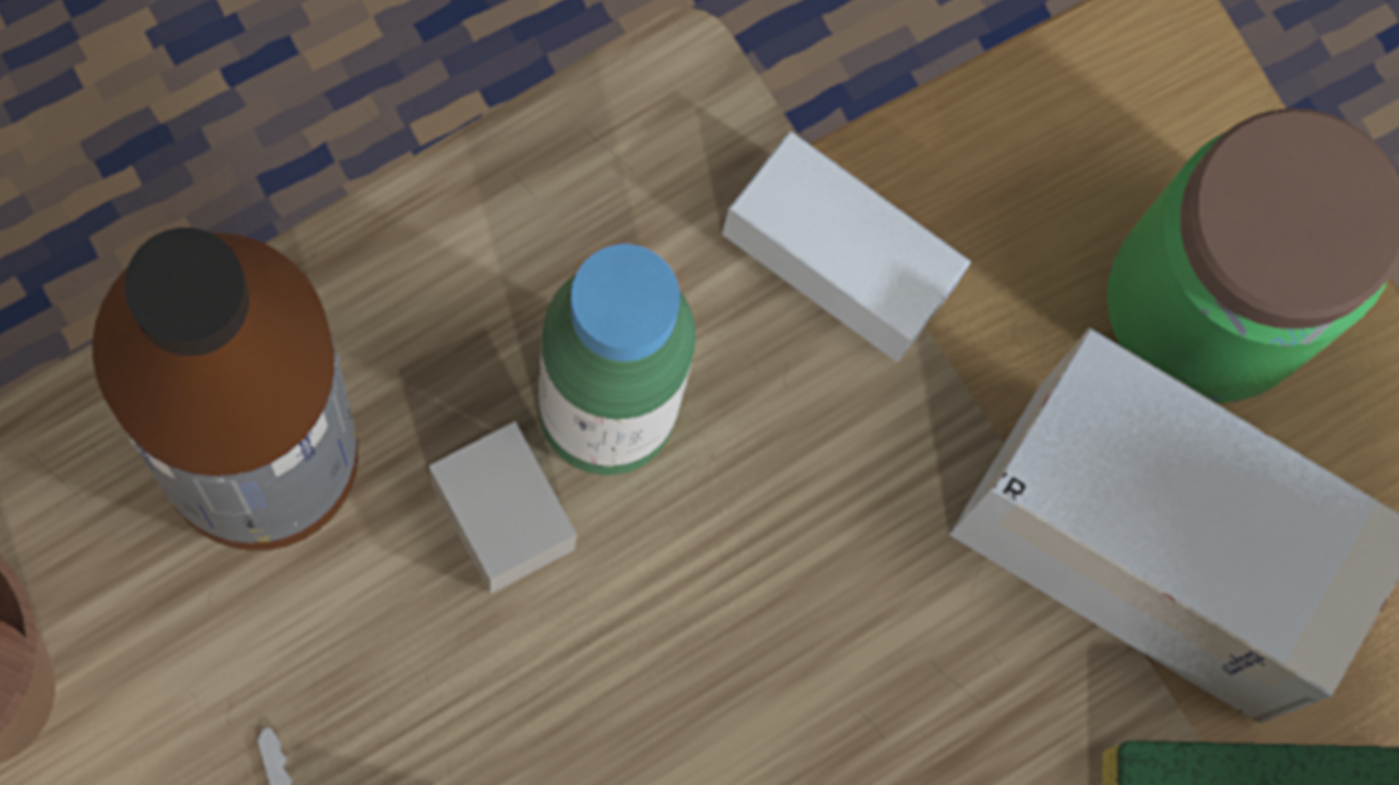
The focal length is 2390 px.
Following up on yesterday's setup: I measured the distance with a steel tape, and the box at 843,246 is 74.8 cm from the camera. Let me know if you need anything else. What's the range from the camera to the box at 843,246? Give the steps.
Depth = 74.8 cm (as stated)
So the depth is 74.8 cm.
